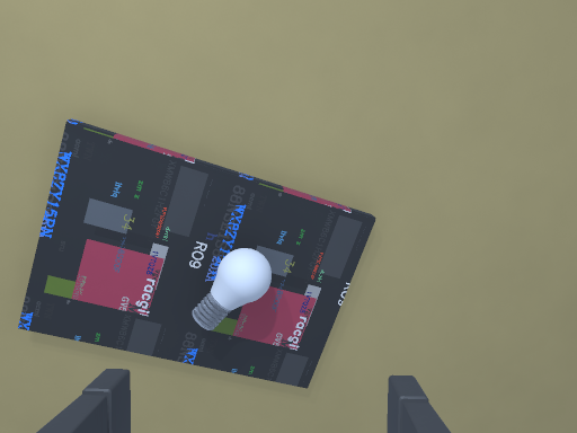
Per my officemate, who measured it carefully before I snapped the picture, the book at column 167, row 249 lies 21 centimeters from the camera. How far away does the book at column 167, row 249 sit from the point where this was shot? 21 centimeters
